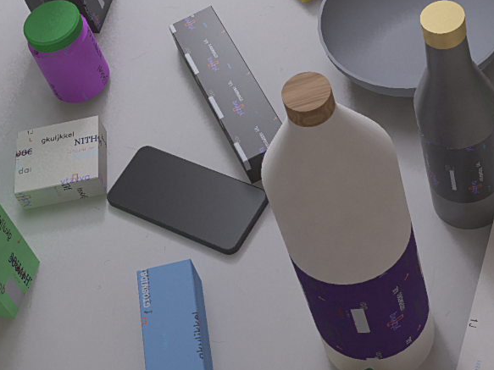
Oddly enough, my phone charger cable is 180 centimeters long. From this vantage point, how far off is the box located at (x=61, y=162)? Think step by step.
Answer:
Real size ~ 8.6 cm
Opposite edges: (15, 171), (106, 153)
Size in the image = sqrt((106 - 15)**2 + (171 - 153)**2) = 93 px
Focal length ~ 1190 px
Distance from the camera = focal length * real size / size in the image = 1190 * 8.6 / 93 = 110.0 cm
